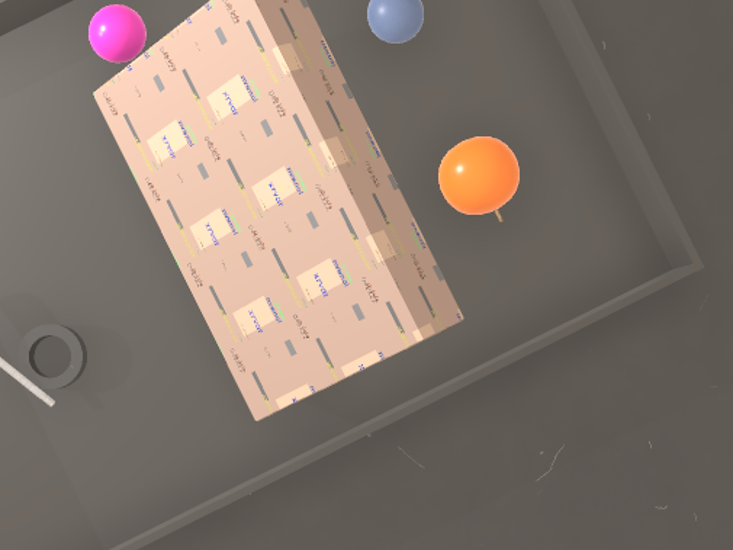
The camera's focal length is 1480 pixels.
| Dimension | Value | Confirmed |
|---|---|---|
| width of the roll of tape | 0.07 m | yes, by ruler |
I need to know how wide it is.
0.07 m
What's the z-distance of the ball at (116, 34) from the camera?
1.49 m
